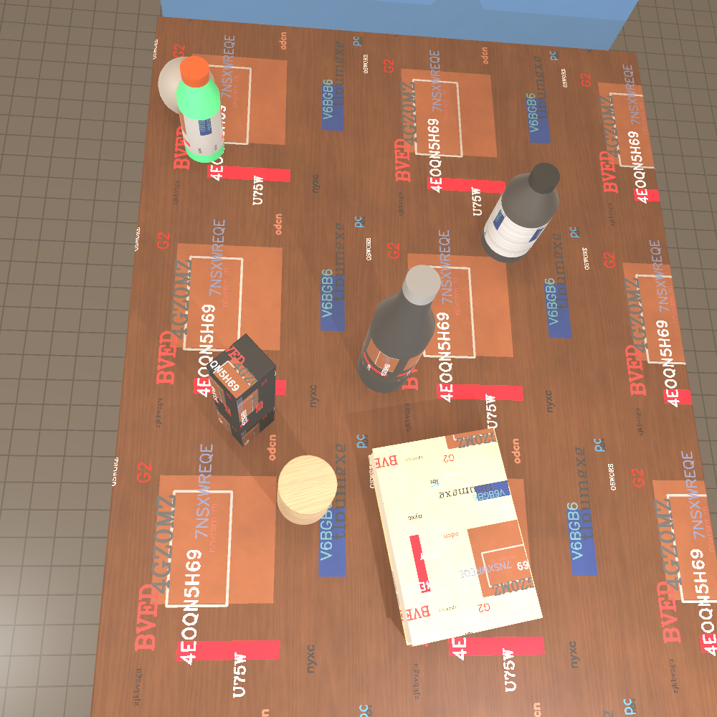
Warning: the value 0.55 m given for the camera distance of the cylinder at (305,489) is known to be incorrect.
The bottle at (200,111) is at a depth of 0.82 m.
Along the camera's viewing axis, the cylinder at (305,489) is 0.71 m out.
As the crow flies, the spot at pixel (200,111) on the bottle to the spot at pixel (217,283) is 0.19 m.
